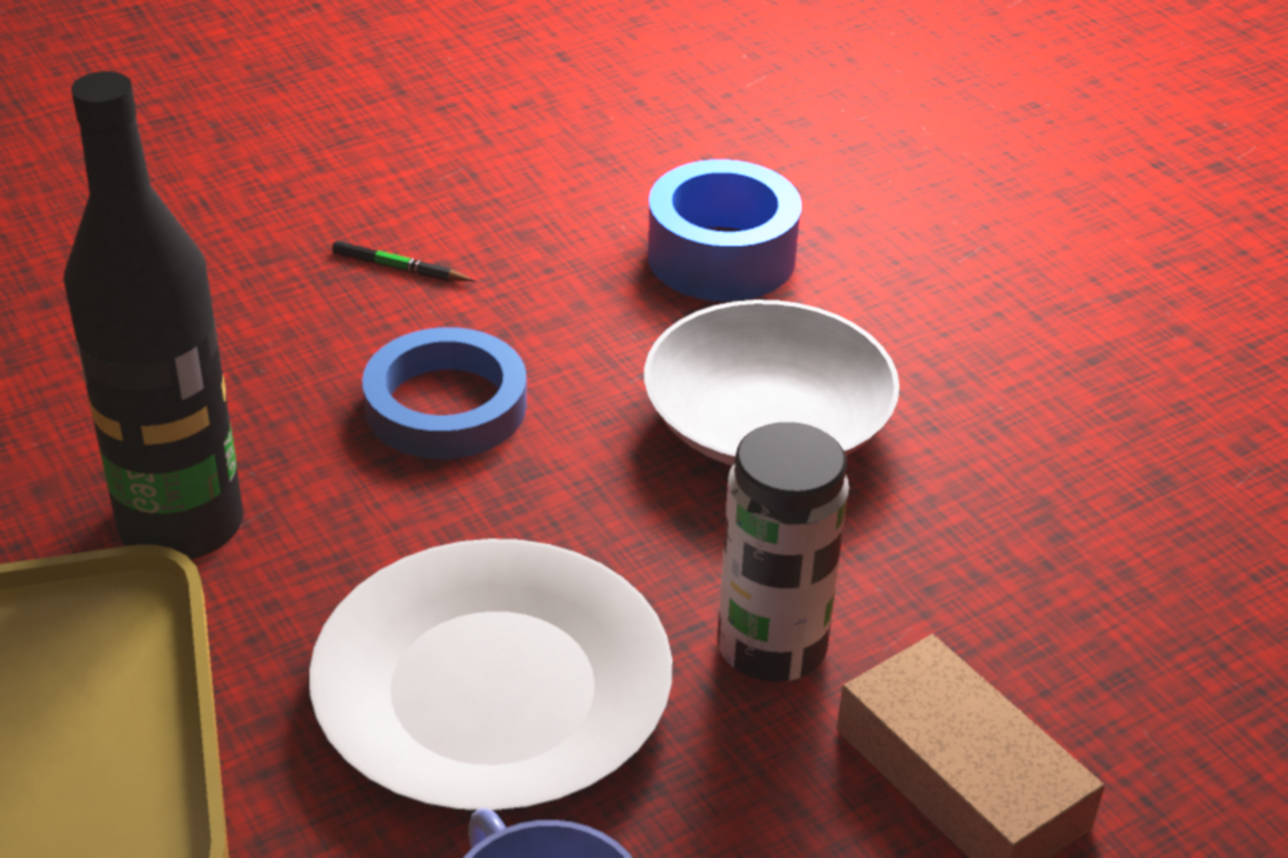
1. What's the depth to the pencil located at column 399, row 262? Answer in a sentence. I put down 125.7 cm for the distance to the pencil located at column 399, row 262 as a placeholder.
Measured from the camera, the pencil located at column 399, row 262 is 136 cm away.
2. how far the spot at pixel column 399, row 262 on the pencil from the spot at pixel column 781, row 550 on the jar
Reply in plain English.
Straight-line distance, the spot at pixel column 399, row 262 on the pencil to the spot at pixel column 781, row 550 on the jar: 46.9 cm.
